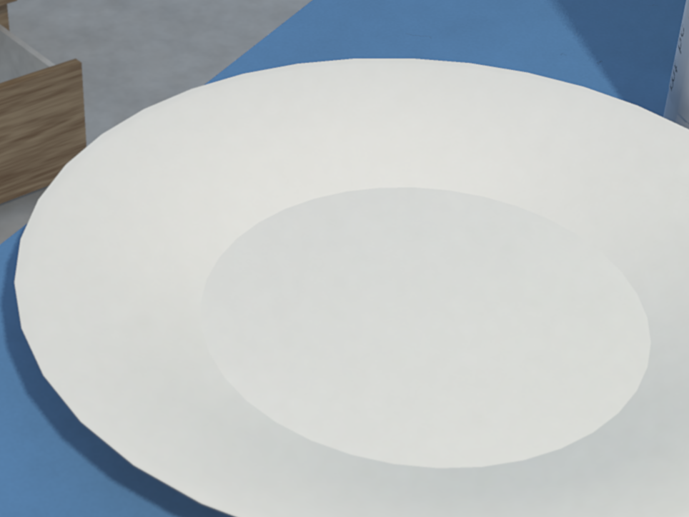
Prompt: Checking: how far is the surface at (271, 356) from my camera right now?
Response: approximately 29.4 centimeters

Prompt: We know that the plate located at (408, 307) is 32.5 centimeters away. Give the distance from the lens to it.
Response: 32.5 centimeters

